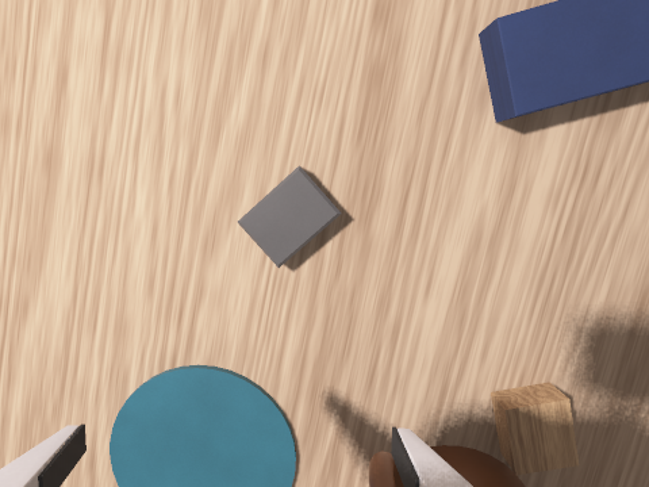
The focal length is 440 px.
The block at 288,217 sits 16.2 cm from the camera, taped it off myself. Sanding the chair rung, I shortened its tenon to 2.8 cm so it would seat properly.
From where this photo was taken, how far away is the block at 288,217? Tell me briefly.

According to the information above, 16.2 cm.

